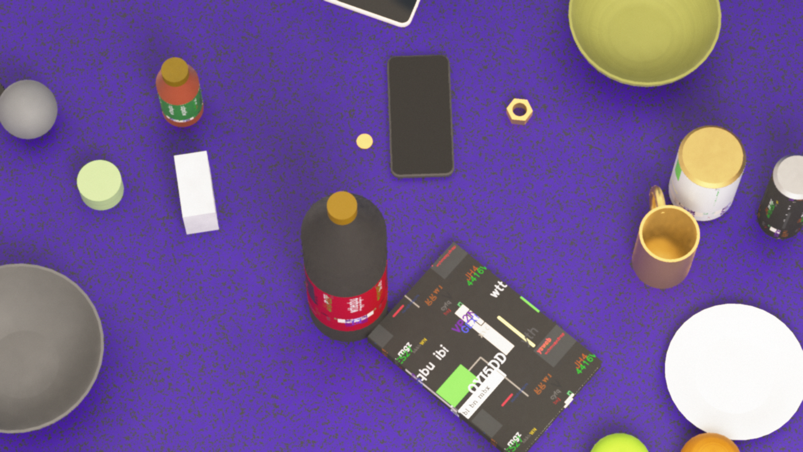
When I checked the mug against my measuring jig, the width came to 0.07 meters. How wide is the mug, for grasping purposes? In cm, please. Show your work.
Real size = 7.0 cm (given)
There's nothing to calculate: the width is 7.0 cm.
